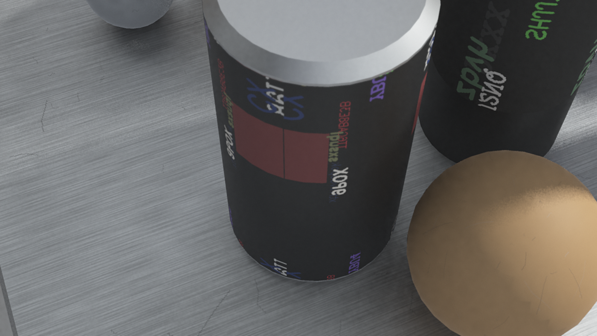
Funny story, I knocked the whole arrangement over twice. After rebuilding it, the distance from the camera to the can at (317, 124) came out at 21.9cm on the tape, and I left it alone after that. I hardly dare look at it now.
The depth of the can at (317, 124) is 21.9cm.
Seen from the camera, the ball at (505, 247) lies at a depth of 24.2cm.
